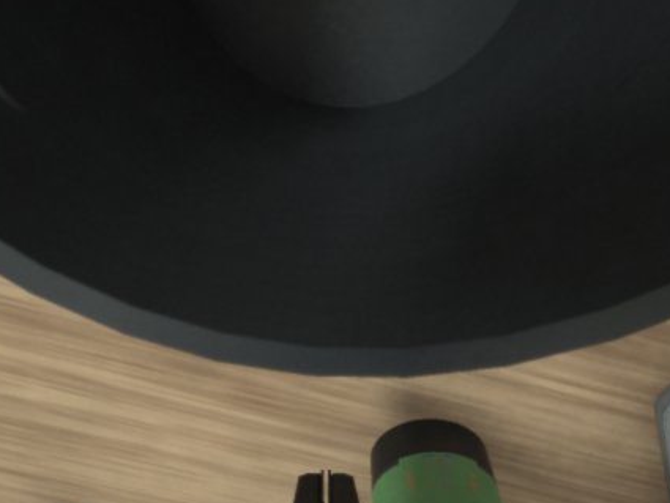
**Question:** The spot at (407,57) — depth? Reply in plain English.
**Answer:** The spot at (407,57) sits about 118 millimeters away.

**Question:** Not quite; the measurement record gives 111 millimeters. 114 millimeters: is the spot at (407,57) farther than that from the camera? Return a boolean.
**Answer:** False

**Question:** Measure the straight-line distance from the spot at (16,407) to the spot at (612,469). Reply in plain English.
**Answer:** I get 218 millimeters.

